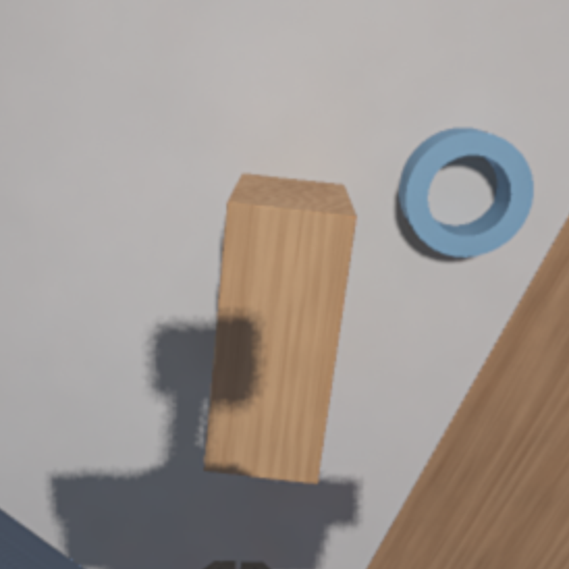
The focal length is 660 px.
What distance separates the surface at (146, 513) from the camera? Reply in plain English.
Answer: The surface at (146, 513) has a depth from the camera of 32.7 centimeters.
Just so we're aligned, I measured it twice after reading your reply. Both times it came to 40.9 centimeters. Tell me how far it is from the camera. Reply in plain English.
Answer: In camera coordinates, the surface at (146, 513) has a depth of 40.9 centimeters.
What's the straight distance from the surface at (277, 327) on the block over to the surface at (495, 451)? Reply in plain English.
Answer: The vector from the surface at (277, 327) on the block to the surface at (495, 451) has a length of 18.3 centimeters.
